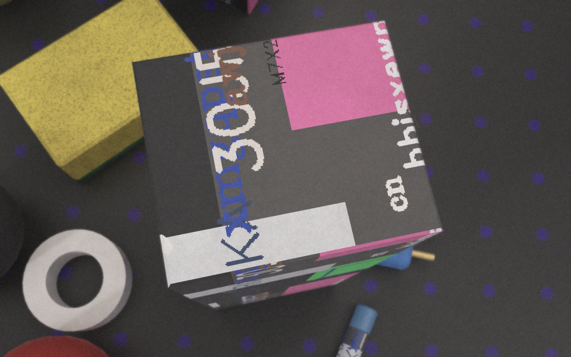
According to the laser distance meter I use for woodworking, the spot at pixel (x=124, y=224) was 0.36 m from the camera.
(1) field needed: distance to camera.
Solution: 0.36 m
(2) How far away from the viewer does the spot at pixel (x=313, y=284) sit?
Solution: 0.296 m
